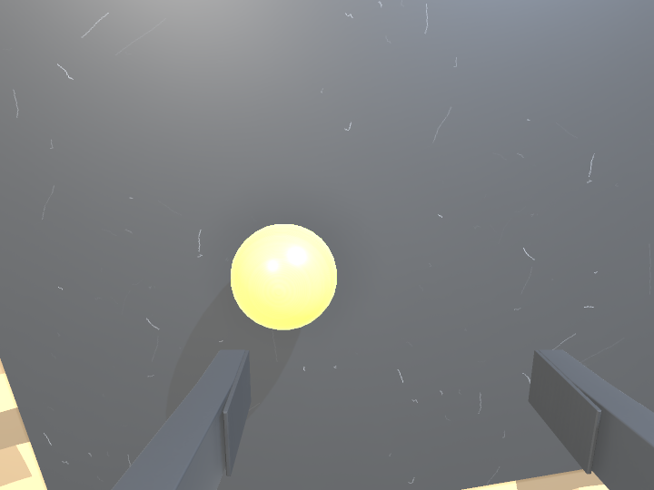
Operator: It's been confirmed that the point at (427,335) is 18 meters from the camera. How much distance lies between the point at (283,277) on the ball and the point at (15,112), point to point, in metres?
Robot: 0.21 meters
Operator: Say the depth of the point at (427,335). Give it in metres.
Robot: 18 meters can't be right. It looks like about 0.309 meters.
